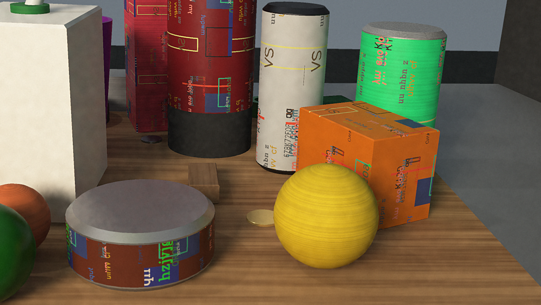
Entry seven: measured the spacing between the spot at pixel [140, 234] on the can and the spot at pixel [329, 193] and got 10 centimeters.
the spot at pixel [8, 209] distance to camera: 31 centimeters
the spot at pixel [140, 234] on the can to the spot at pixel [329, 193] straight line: 10 centimeters
